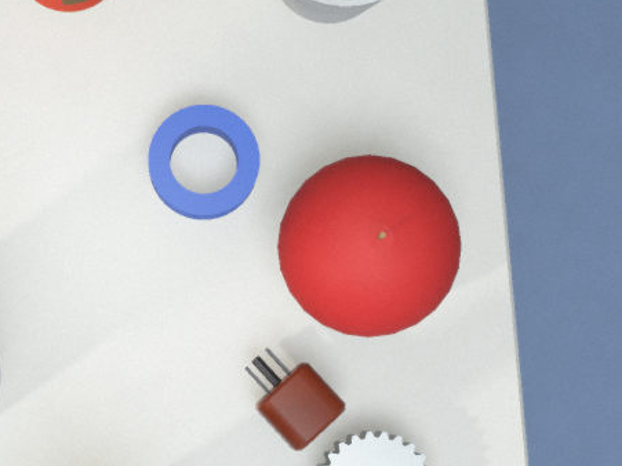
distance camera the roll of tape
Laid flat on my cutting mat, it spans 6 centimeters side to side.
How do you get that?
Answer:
True size = 6.0 cm (as stated)
Edges: (148, 162), (258, 162)
Size in pixels = 258 − 148 = 110 px
Focal length ≈ 1520 px
Depth = focal length × true size ÷ size in pixels = 1520 × 6.0 ÷ 110 = 82.9 cm
